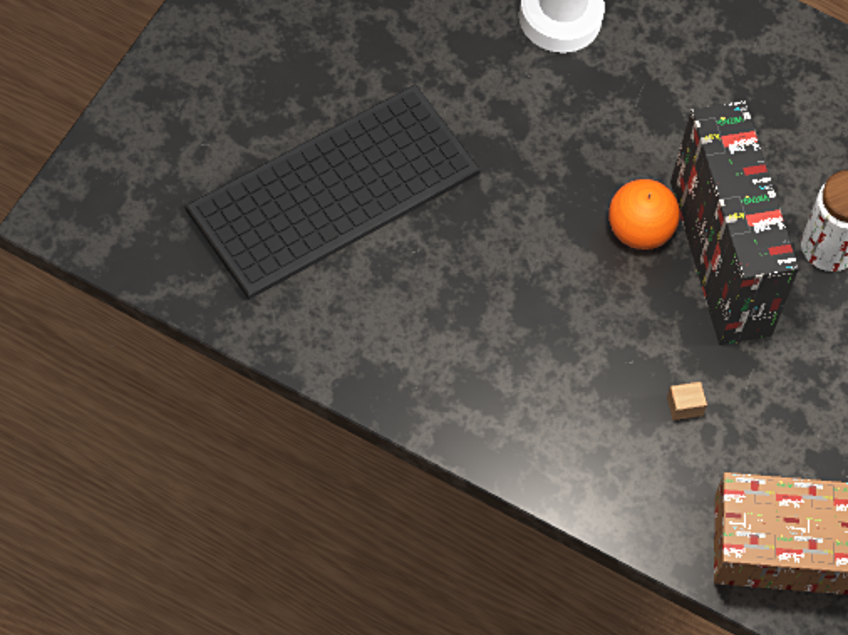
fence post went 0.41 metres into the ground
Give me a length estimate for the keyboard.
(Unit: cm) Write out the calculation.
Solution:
Distance from the camera ≈ 291.3 cm
Edges: (216, 252), (446, 127)
Apparent size = √((446 - 216)² + (252 - 127)²) = 262 px
Focal length ≈ 2660 px
Actual size = distance from the camera × apparent size / focal length = 291.3 × 262 / 2660 = 28.7 cm
